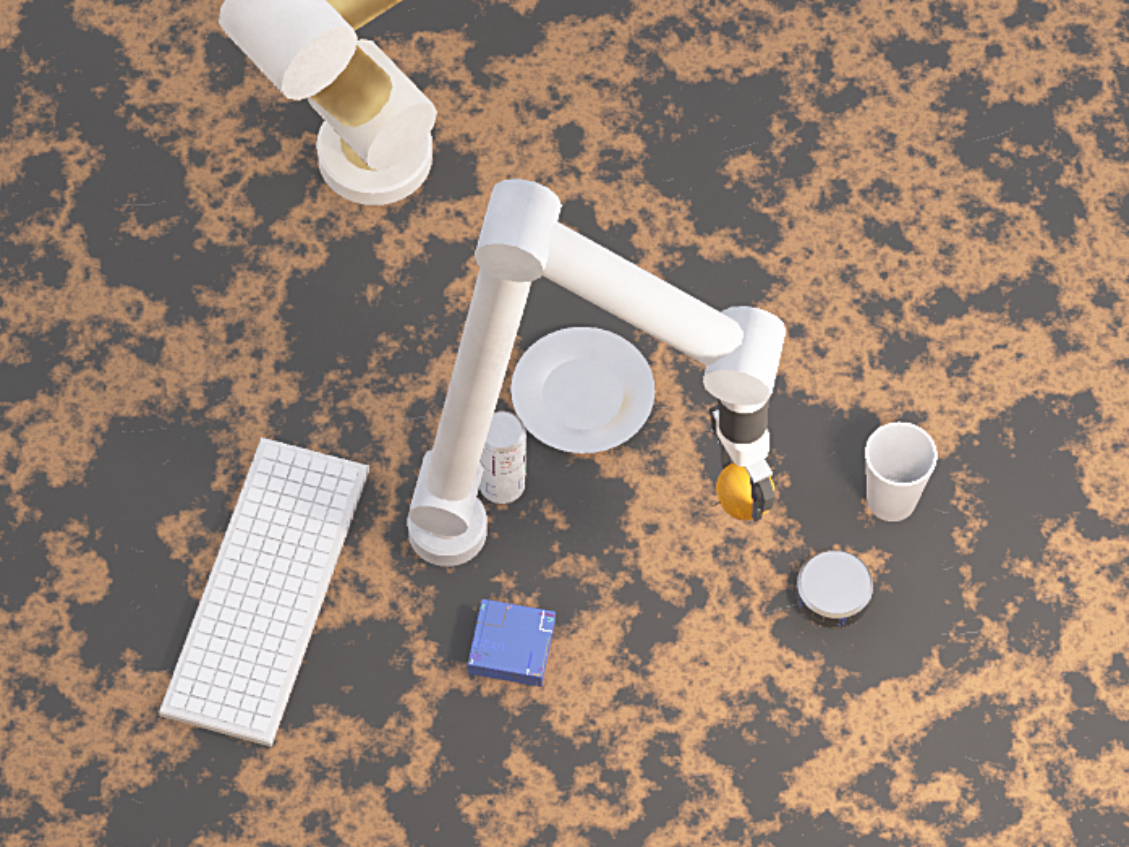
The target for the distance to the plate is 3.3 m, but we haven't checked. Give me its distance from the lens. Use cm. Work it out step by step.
Physical size ≈ 16.3 cm
Edge pixels: (512, 390), (653, 390)
Size in pixels = 653 - 512 = 141 px
Focal length ≈ 3460 px
Depth = focal length * physical size / size in pixels = 3460 * 16.3 / 141 = 400.0 cm
